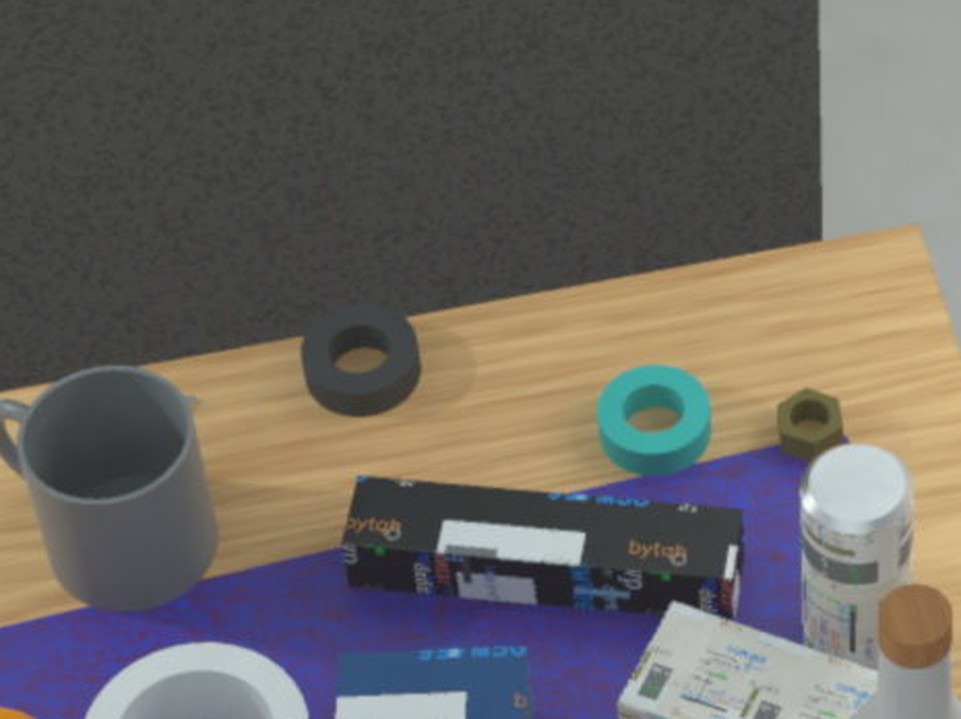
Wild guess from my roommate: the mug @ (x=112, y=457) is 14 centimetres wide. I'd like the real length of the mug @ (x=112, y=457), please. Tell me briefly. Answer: Probably 12 centimetres.
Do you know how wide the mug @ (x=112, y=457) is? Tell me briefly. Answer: The mug @ (x=112, y=457): about 8 centimetres.
